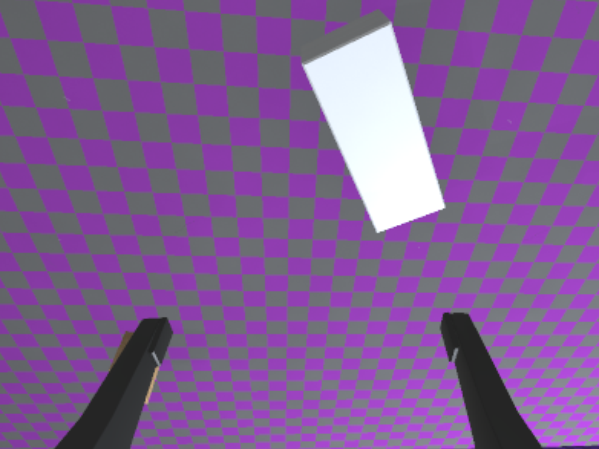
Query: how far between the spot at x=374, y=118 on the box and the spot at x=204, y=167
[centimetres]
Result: 9.1 cm
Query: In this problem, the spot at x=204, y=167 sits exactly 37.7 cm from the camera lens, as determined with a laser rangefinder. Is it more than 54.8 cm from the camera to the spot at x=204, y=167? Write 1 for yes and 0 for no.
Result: 0
